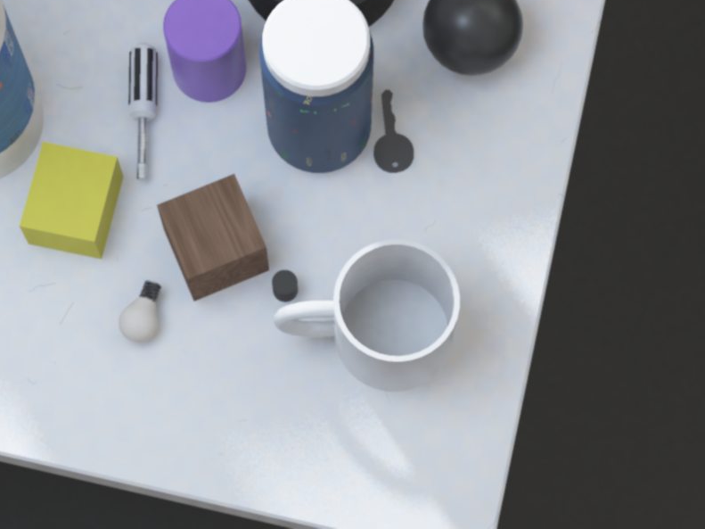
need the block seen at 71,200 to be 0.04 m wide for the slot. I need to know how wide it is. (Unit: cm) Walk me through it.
Depth ~ 125.4 cm
Edge pixels: (29, 188), (114, 211)
Apparent span = sqrt((114 - 29)**2 + (211 - 188)**2) = 88 px
Focal length ~ 2010 px
Physical span = depth * apparent span / focal length = 125.4 * 88 / 2010 = 5.5 cm
